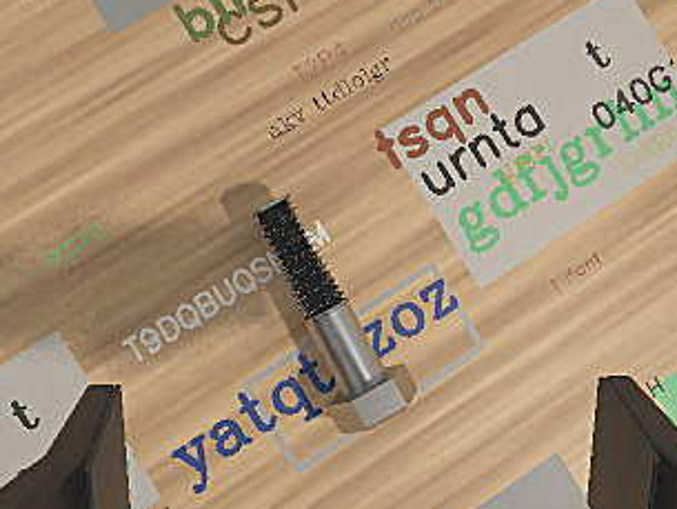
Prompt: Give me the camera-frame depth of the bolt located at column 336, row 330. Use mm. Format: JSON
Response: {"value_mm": 217}

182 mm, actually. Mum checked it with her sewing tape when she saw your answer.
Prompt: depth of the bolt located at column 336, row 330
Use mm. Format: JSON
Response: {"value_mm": 182}

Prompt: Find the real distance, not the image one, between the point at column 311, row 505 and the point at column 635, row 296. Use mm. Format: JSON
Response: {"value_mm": 83}

